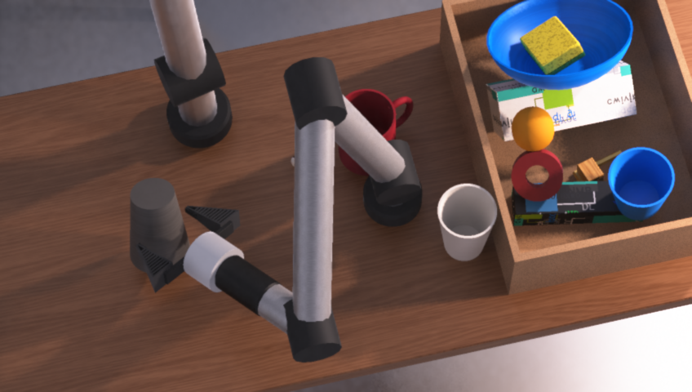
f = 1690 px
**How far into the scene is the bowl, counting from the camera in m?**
around 2.37 m

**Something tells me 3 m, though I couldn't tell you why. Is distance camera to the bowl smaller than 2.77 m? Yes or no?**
yes

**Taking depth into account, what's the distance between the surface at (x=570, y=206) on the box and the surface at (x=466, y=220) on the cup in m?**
around 0.14 m

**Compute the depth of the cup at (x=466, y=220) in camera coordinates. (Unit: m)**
around 2.32 m

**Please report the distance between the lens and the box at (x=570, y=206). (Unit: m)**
around 2.3 m

